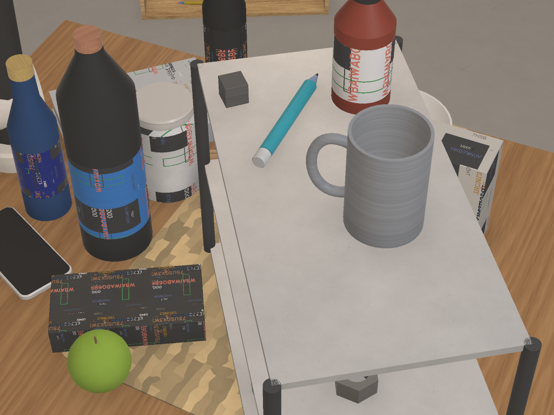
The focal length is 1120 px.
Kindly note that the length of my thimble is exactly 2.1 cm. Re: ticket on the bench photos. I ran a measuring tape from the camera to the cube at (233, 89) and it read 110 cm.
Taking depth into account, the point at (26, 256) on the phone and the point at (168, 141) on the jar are 22.1 cm apart.
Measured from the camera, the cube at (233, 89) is 110 cm away.
